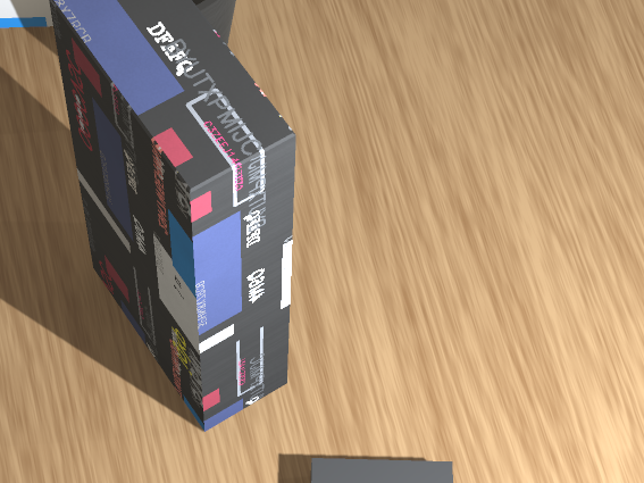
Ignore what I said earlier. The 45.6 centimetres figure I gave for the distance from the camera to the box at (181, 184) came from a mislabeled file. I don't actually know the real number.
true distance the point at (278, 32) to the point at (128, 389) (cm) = 18.1
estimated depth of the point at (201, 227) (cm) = 56.2
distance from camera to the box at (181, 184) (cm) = 54.4
